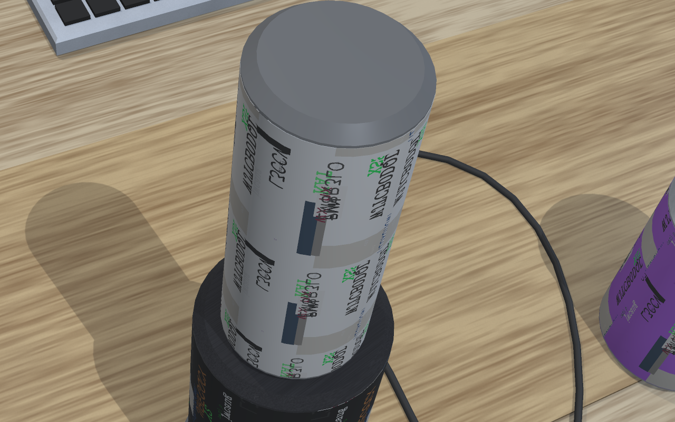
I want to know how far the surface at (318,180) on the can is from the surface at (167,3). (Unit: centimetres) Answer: 41.3 centimetres
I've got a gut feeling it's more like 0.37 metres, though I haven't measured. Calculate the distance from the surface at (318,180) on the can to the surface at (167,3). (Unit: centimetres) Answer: 41.3 centimetres
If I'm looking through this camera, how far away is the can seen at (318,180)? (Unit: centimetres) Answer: 29.3 centimetres
